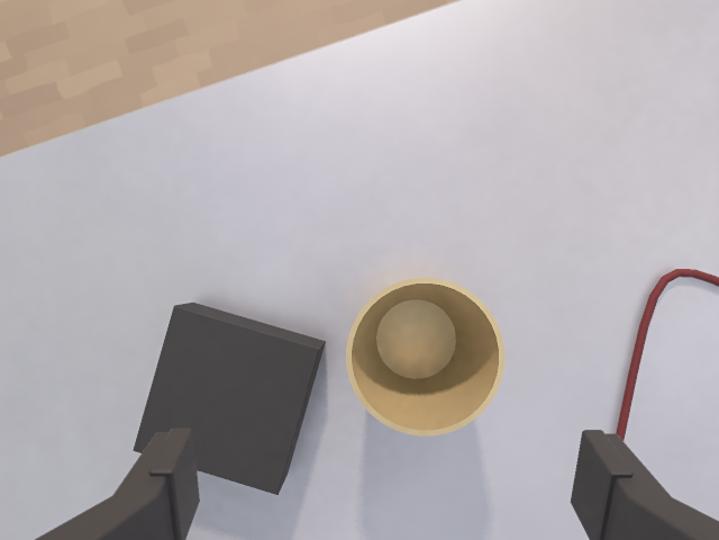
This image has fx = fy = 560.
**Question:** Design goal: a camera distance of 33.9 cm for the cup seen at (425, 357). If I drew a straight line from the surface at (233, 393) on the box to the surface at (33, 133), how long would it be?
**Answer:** My estimate is 124.7 cm.

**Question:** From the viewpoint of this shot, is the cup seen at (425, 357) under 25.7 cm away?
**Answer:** no

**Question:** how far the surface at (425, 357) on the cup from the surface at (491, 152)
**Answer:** Around 14.4 cm, point to point.

